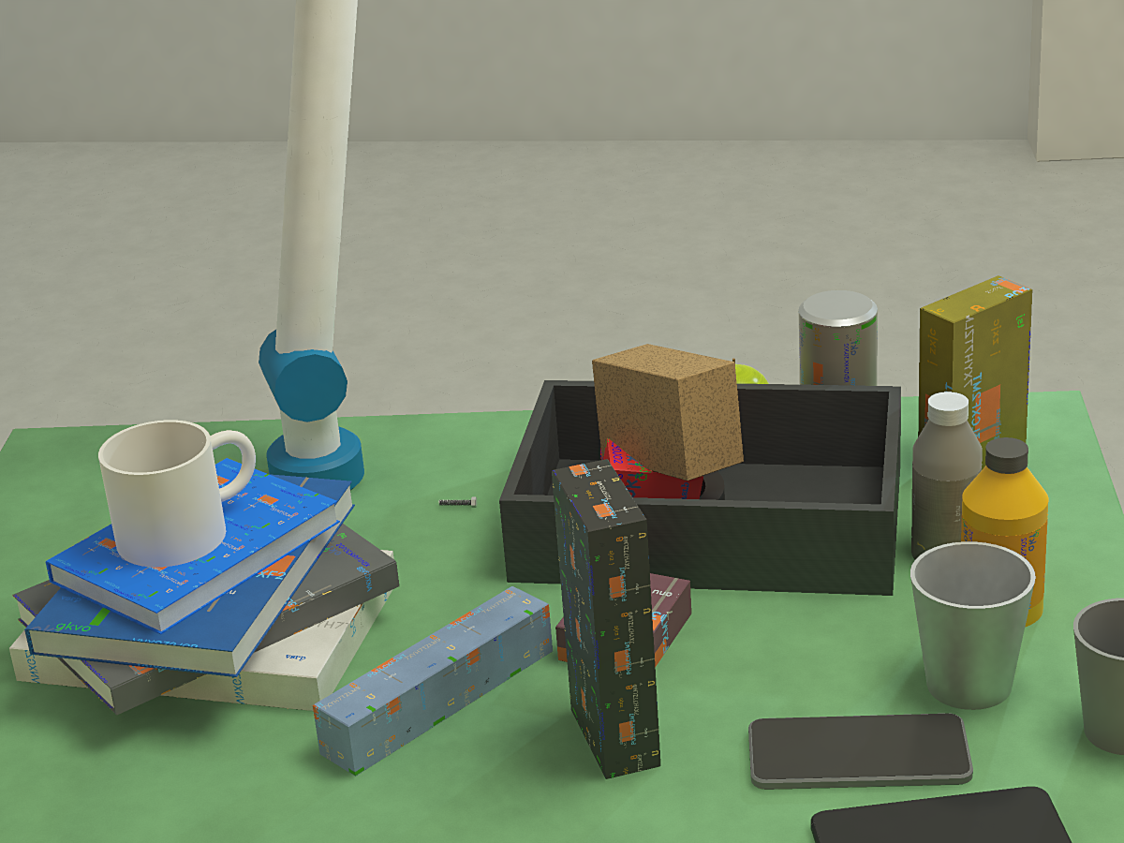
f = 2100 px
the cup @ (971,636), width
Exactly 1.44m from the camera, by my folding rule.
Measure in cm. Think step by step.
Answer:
Distance from the camera = 144.0 cm, as given
Edges: (916, 613), (1021, 636)
Apparent size = √((1021 - 916)² + (636 - 613)²) = 107 px
Physical size = distance from the camera × apparent size / focal length = 144.0 × 107 / 2100 = 7.3 cm
